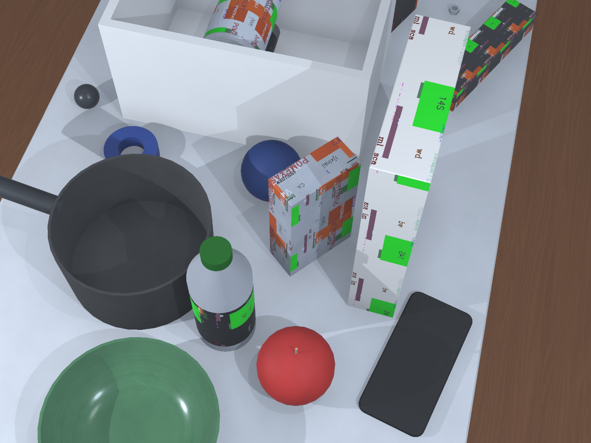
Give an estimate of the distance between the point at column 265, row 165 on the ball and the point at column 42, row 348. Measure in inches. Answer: They're about 12.3 inches apart.
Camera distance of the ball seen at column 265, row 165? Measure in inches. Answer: 38.1 inches from the camera.
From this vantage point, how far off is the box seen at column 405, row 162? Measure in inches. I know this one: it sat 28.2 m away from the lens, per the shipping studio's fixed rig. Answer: 28.2 m can't be right. It looks like about 28.2 inches.
